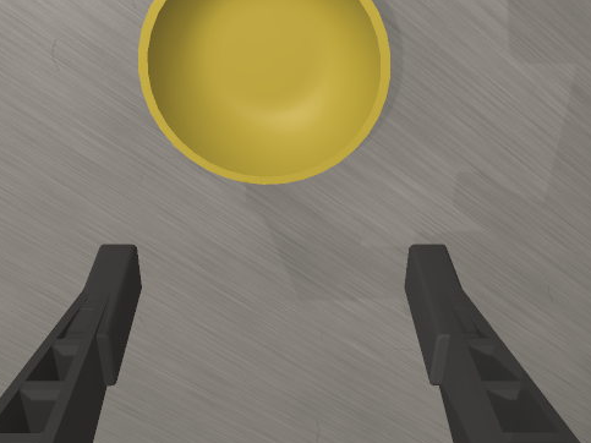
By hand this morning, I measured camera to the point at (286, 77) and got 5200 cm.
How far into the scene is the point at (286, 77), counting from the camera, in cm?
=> It looks closer to 24.2 cm, so I'd double-check that 5200 cm.
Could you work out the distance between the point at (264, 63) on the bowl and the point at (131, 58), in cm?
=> 4.7 cm
